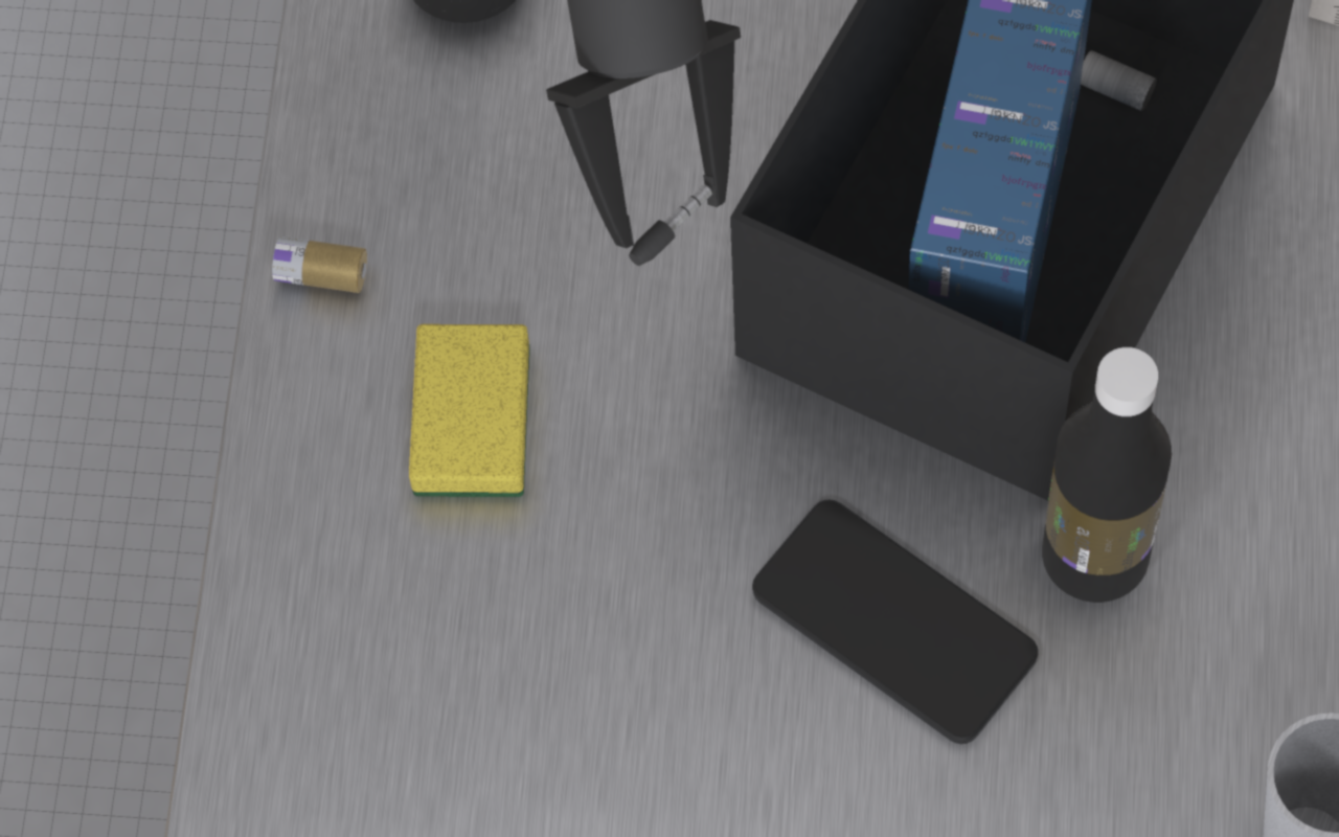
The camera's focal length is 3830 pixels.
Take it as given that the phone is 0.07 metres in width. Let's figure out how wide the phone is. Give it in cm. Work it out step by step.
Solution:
Real span: about 7.0 cm (given)
There's nothing to calculate: the width is 7.0 cm.
